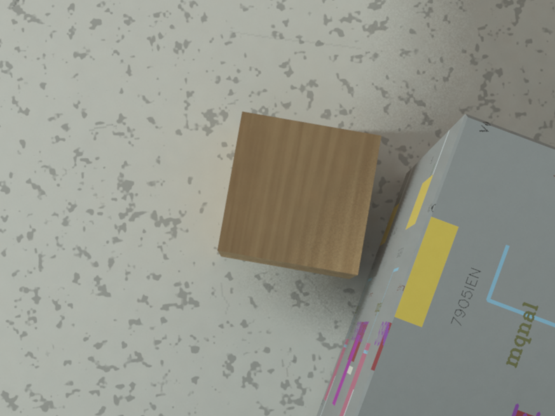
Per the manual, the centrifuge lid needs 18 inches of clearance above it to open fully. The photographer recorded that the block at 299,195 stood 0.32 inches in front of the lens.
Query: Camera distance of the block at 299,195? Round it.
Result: 0.32 inches can't be right. It looks like about 19 inches.
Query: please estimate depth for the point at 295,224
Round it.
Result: It's roughly 19 inches from the lens.
